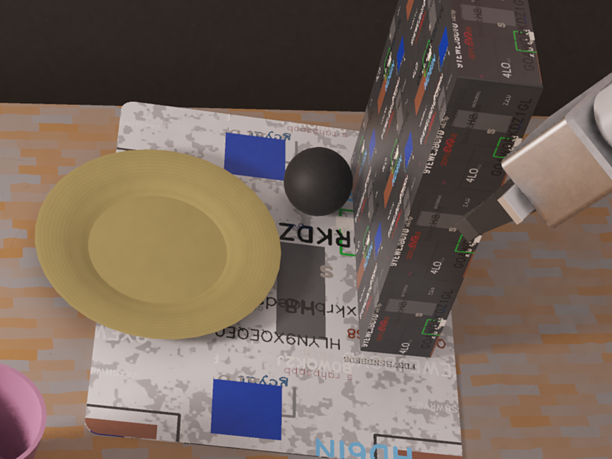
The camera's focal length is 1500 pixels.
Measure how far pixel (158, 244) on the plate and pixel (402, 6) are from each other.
26.6 centimeters
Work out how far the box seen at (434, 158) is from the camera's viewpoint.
99.7 centimeters
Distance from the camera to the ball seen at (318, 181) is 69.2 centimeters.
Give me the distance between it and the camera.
69.2 centimeters
